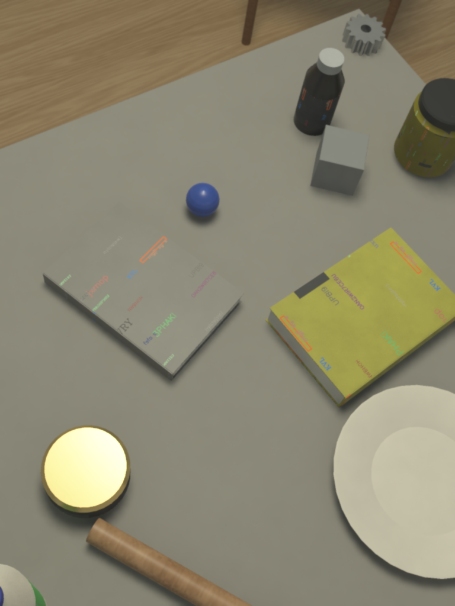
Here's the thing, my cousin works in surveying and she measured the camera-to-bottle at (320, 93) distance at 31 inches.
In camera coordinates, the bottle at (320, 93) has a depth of 31 inches.
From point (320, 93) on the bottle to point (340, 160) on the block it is 2.9 inches.
